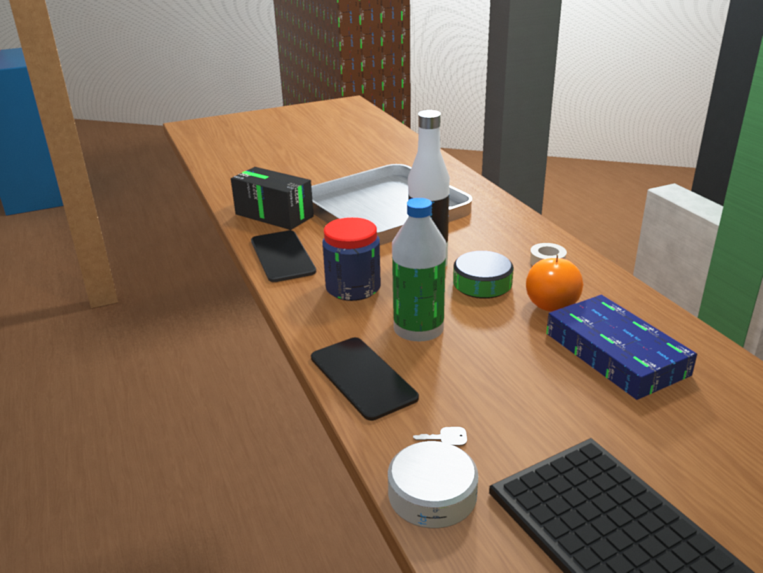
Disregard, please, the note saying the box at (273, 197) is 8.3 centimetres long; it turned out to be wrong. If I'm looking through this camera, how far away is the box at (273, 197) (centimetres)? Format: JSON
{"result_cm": 120.5}
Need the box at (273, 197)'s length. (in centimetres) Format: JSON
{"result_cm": 14.3}
